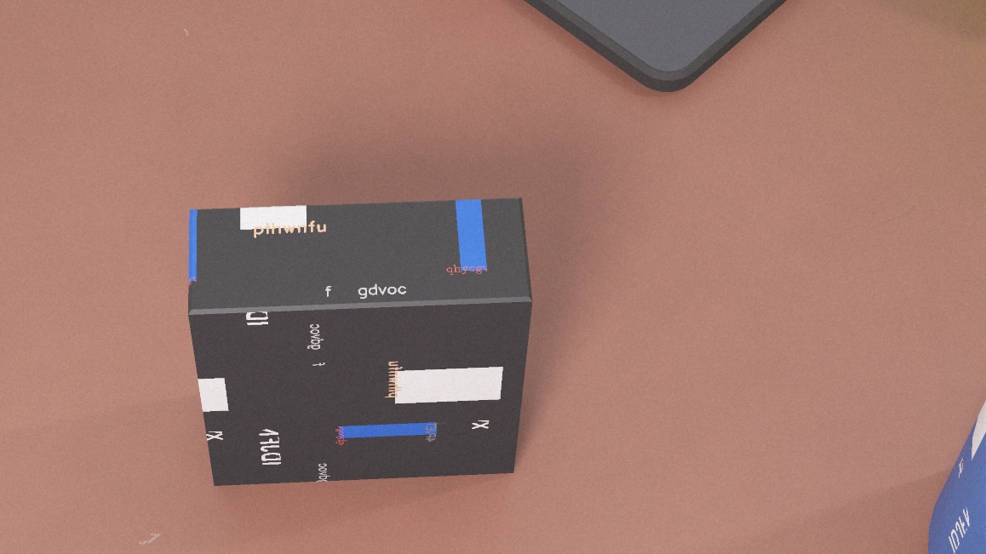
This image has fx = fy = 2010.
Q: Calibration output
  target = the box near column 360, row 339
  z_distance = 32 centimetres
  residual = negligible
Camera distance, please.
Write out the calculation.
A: Depth = 32.0 cm (your figure)
So the depth is 32.0 cm.
